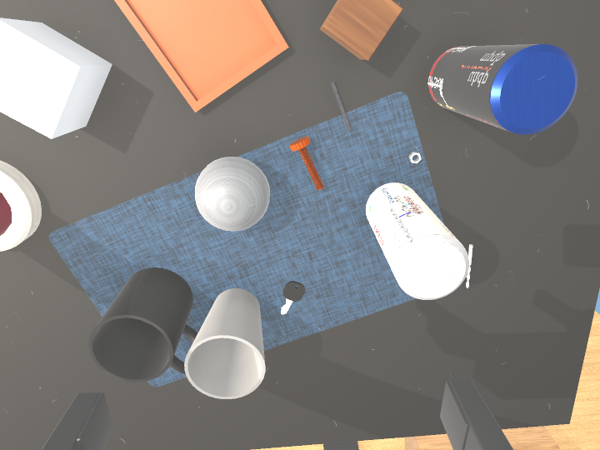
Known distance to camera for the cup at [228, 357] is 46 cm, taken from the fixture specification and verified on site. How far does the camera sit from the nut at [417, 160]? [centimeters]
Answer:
43 cm from the camera.
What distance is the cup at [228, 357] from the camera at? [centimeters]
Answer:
You said it's 46 cm.
